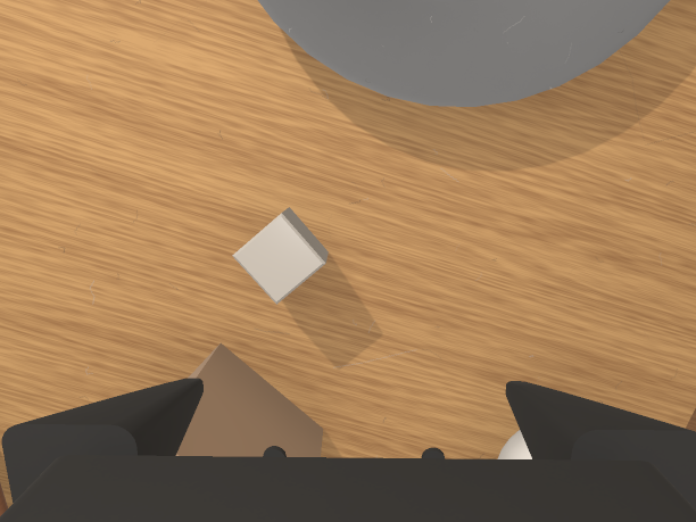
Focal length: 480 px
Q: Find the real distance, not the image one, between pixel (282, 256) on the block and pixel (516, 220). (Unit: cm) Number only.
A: 11
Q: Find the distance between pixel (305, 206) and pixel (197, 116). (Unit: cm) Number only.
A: 6.2
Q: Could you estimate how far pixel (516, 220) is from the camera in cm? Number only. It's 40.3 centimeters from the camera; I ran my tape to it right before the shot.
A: 40.3
